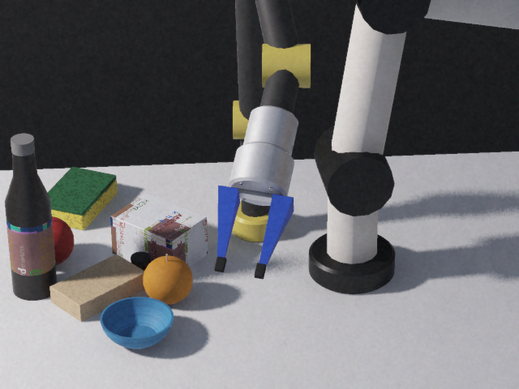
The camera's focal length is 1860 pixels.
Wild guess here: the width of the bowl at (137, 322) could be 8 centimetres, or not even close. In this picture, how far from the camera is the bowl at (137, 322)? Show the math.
True size ≈ 9.2 cm
Opposite edges: (100, 322), (172, 322)
Size in the image = 172 − 100 = 72 px
Depth = focal length × true size ÷ size in the image = 1860 × 9.2 ÷ 72 = 237.7 cm
